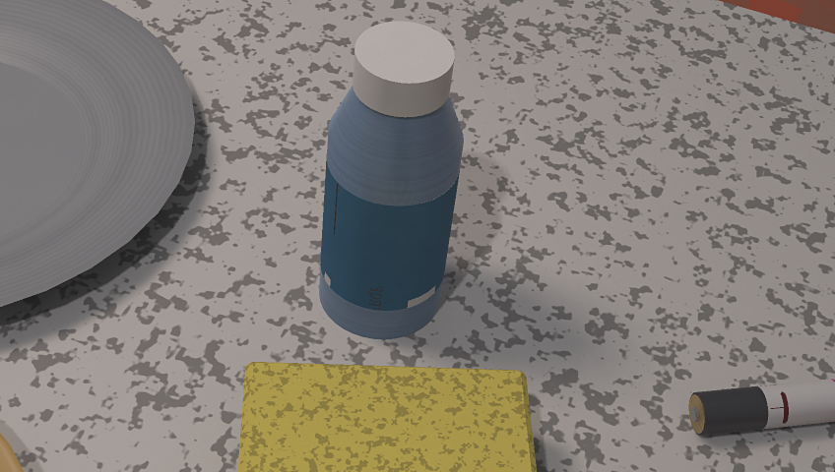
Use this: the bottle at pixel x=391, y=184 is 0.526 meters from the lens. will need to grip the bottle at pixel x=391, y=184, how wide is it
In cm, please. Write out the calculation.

Depth = 52.6 cm (from the question)
Endpoints: (325, 175), (457, 184)
Span in pixels = sqrt((457 - 325)^2 + (184 - 175)^2) = 132 px
Focal length ≈ 1390 px
Actual span = depth * span in pixels / focal length = 52.6 * 132 / 1390 = 5.0 cm
